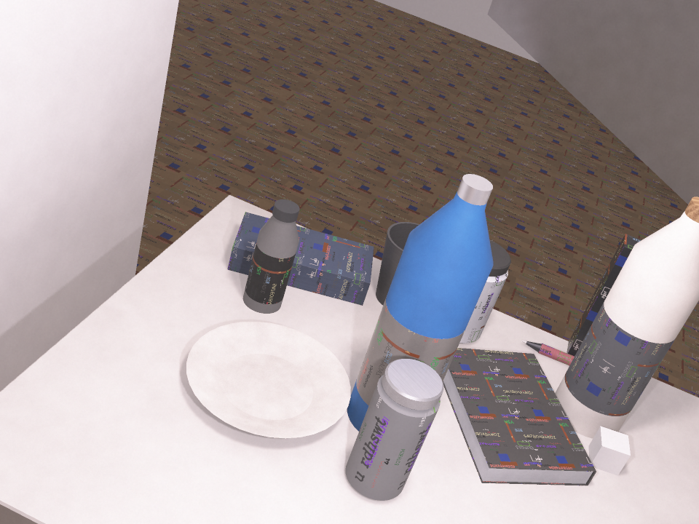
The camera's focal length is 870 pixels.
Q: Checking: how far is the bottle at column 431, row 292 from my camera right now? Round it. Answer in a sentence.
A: The camera is separated from the bottle at column 431, row 292 by 33 in.
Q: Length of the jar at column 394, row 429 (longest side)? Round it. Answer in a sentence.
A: The overall length of the jar at column 394, row 429 works out to 6 in.
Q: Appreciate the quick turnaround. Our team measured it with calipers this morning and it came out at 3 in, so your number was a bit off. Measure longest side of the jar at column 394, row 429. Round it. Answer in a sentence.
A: Along its longest axis, the jar at column 394, row 429 measures 3 in.
